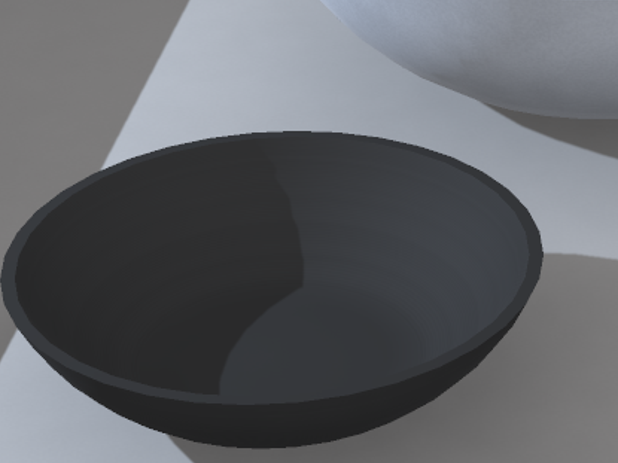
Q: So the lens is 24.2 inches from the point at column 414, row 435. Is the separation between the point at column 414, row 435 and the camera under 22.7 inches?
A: No.
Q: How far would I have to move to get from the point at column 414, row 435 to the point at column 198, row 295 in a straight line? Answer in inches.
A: 3.1 inches.
